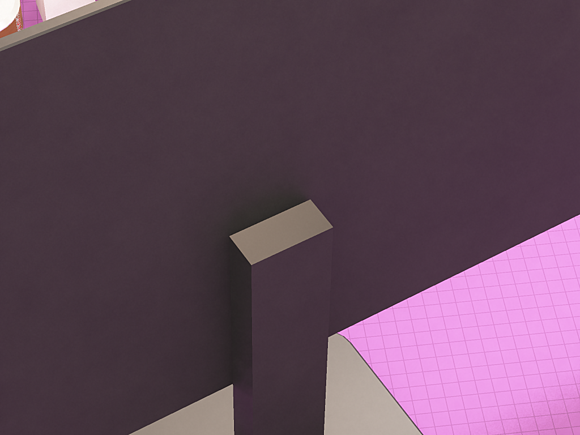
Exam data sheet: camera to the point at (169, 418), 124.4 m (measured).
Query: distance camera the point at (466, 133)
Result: 106.7 cm
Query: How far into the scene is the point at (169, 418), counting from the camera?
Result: I think there's been a mix-up: it looks like 124.4 cm, not 124.4 m.
